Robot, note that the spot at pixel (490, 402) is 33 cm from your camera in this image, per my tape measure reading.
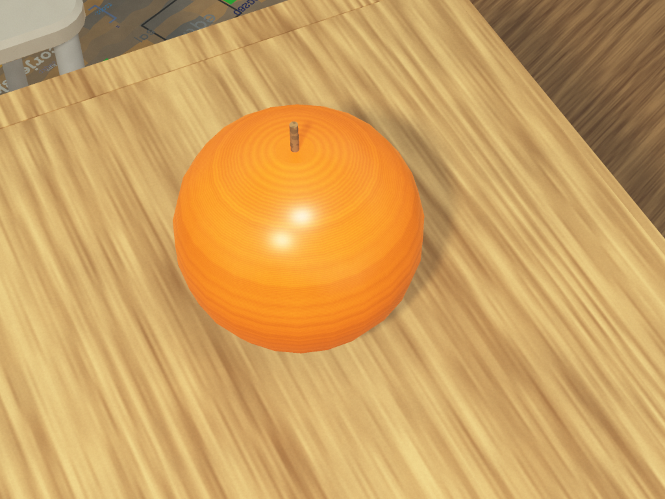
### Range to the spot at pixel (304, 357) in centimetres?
approx. 34 cm

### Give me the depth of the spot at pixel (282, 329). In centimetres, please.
approx. 31 cm

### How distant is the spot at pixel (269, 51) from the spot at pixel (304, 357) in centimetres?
approx. 11 cm

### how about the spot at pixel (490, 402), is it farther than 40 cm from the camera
no

